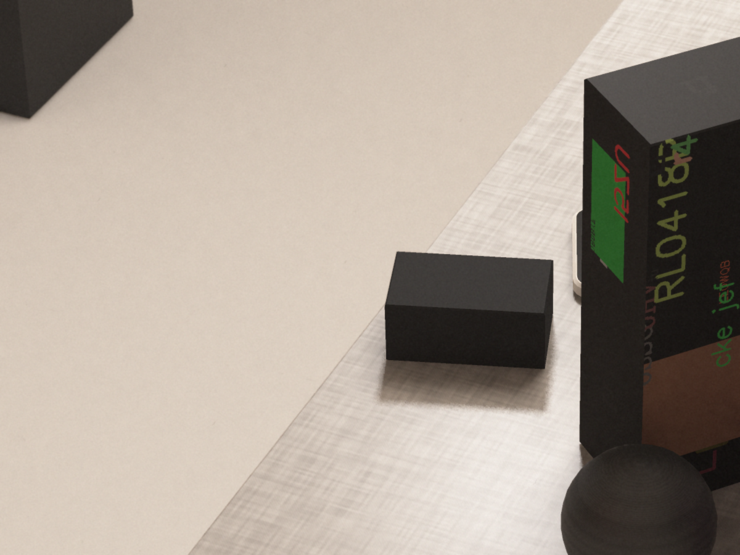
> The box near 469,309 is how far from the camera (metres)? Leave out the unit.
1.5
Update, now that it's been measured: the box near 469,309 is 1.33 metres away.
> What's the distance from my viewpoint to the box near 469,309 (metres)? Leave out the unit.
1.33
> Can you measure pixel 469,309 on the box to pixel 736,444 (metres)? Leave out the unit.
0.13
